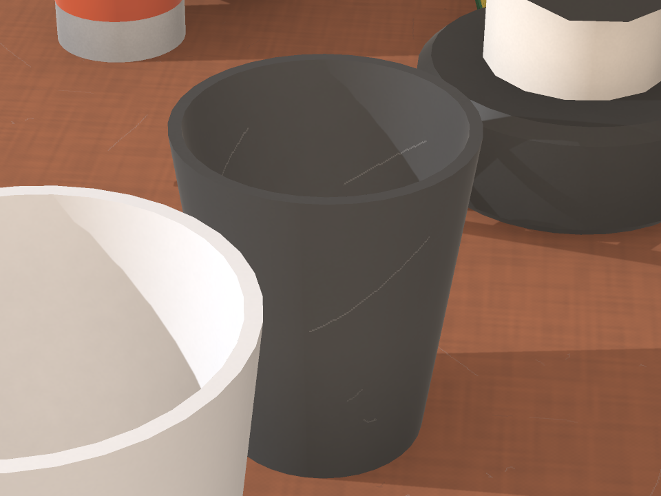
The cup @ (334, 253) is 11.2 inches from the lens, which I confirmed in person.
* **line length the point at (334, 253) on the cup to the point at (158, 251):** 2.2 inches
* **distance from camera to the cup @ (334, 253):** 11.2 inches
